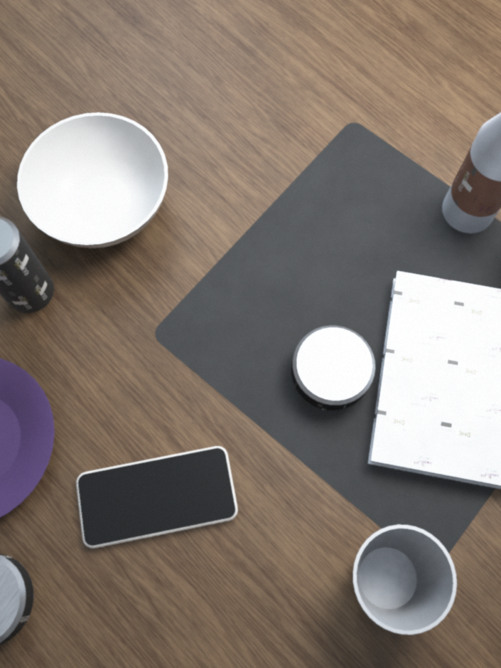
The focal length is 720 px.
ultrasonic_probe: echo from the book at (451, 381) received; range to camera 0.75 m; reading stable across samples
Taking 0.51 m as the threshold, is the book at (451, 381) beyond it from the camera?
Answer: yep
